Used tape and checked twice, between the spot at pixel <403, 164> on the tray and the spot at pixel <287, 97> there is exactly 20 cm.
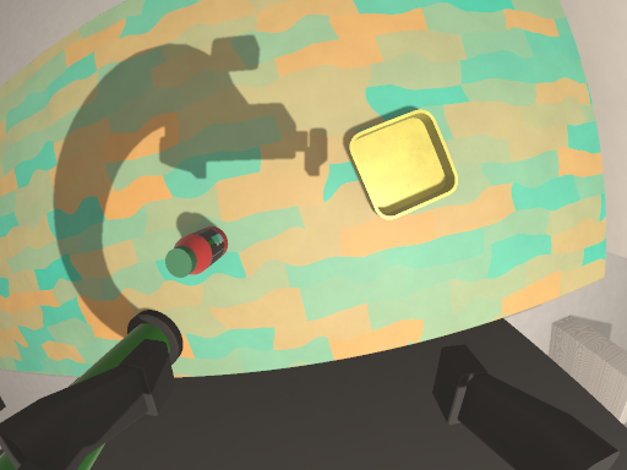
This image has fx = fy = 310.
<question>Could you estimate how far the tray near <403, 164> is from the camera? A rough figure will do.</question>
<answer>roughly 44 cm</answer>
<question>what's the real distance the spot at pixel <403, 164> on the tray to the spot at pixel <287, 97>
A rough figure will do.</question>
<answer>20 cm</answer>
